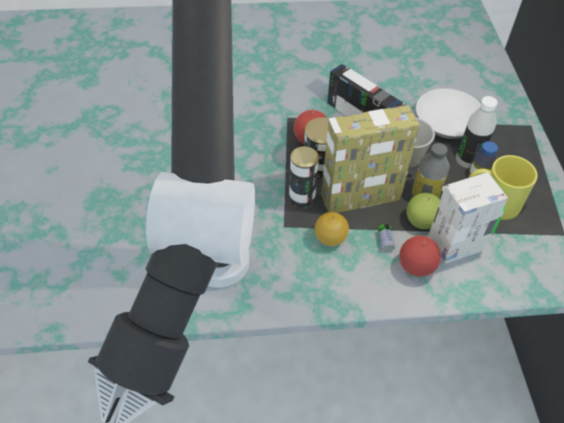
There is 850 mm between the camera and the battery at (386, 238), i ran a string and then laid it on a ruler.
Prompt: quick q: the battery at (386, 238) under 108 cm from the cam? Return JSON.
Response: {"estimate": true}

